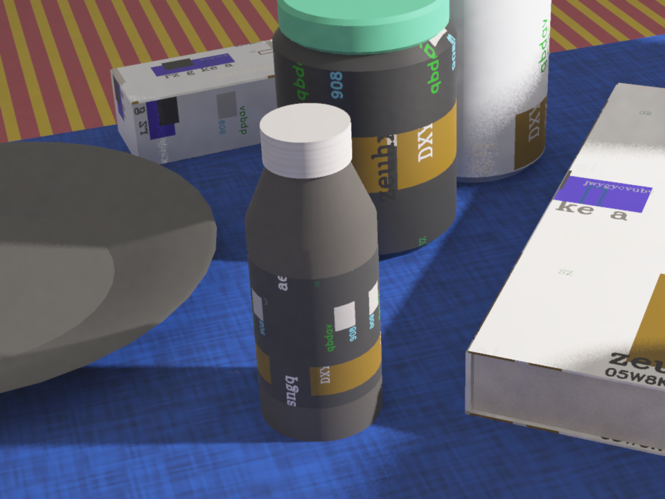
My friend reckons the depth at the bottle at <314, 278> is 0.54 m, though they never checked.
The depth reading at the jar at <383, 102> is 0.556 m.
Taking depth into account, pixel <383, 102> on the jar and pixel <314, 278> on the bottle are 0.122 m apart.
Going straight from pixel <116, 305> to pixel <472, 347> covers 0.156 m.
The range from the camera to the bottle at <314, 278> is 0.459 m.
